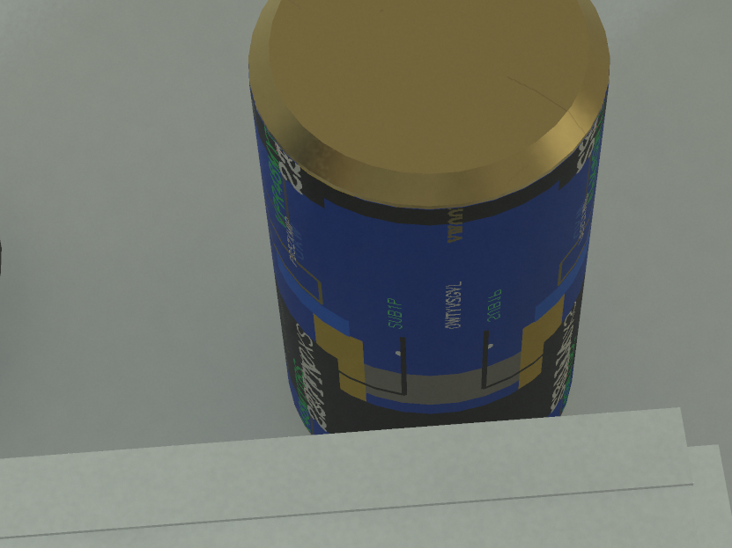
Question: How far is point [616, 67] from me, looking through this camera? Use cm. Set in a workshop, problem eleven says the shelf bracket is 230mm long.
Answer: 49.3 cm.

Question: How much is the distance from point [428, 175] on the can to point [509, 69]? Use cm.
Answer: 2.7 cm.

